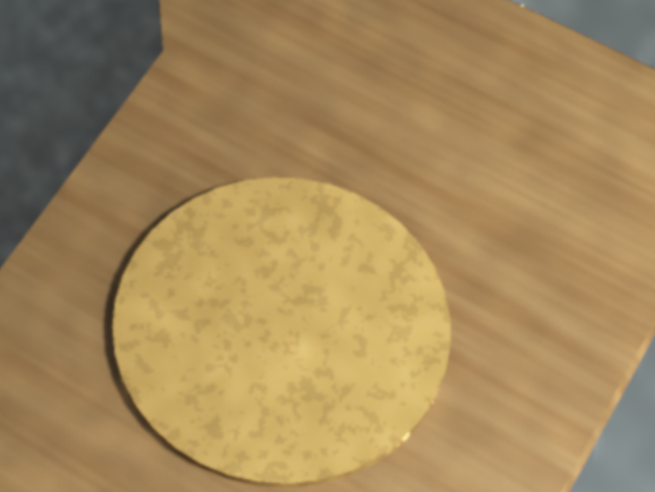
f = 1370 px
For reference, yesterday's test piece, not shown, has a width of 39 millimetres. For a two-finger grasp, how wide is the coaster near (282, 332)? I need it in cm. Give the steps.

Depth ≈ 39.7 cm
Endpoints: (114, 332), (448, 332)
Size in the image = 448 - 114 = 334 px
Physical size = depth · size in the image / focal length = 39.7 · 334 / 1370 = 9.7 cm
